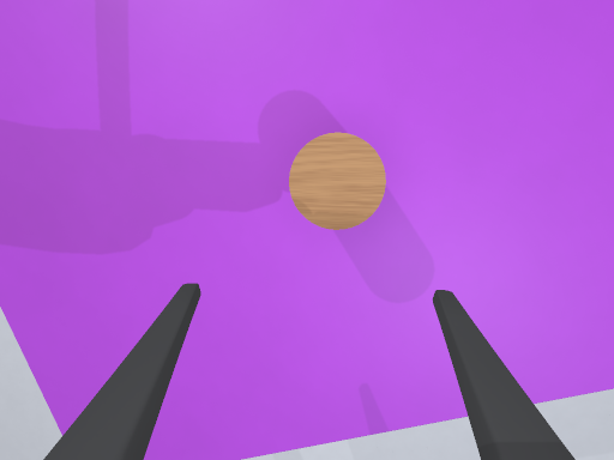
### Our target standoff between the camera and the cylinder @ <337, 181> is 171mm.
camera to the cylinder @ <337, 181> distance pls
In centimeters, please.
About 16.4 cm.

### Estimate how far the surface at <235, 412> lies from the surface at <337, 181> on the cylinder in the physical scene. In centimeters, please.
About 22.2 cm.

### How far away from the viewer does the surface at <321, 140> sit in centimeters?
About 16.1 cm.

